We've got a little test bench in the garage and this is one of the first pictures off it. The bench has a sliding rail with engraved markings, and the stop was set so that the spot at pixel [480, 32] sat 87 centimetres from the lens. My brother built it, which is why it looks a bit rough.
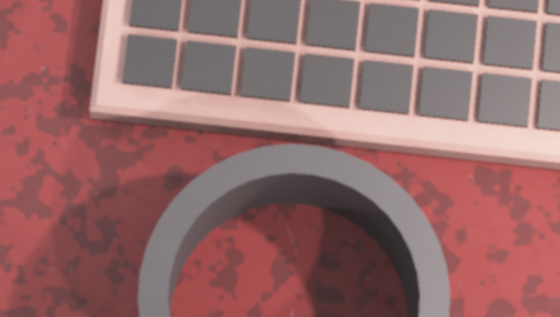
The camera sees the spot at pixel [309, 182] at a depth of 84 centimetres.
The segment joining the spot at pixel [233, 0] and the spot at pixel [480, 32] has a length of 8 centimetres.
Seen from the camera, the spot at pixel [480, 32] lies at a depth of 87 centimetres.
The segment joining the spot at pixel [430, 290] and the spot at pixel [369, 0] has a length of 11 centimetres.
